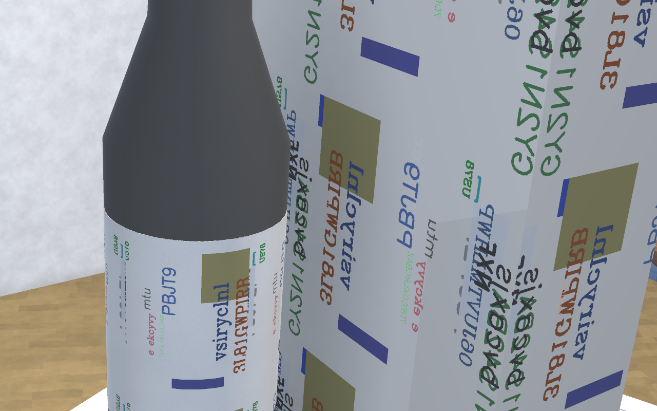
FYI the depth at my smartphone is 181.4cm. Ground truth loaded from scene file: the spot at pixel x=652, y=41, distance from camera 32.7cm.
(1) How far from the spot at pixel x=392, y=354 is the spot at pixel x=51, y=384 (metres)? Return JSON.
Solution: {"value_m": 3.297}
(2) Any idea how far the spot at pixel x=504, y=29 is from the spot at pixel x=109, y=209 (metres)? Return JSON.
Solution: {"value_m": 0.164}
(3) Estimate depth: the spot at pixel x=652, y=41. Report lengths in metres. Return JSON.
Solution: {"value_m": 0.327}
